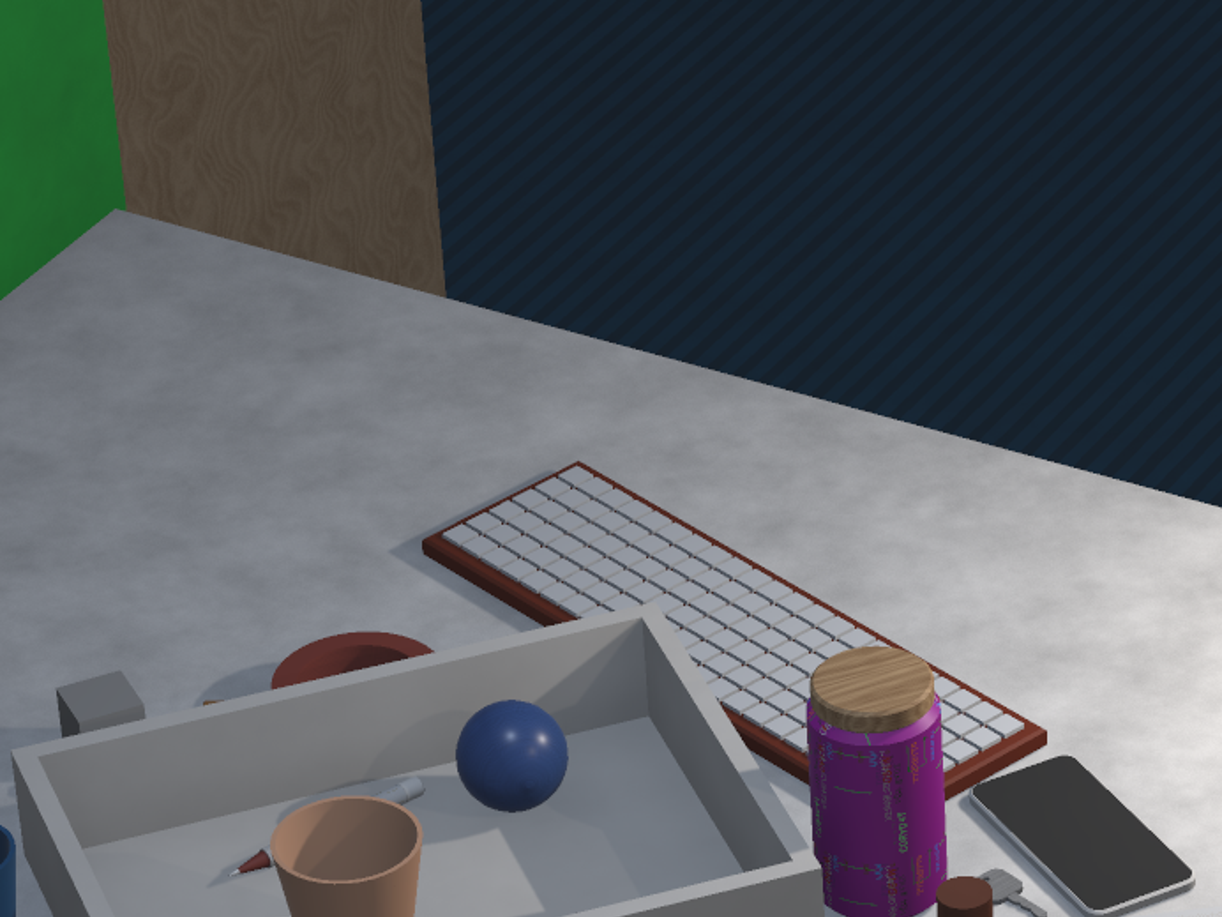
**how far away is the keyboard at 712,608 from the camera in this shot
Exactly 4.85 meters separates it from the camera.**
4.85 meters.

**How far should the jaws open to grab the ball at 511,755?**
0.07 meters.

